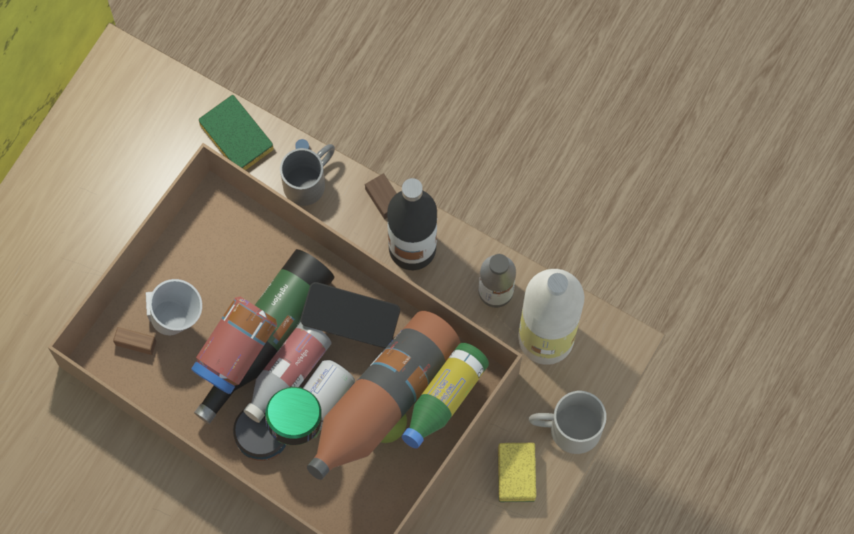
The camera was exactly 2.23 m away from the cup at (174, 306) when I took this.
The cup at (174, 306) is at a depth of 2.23 m.
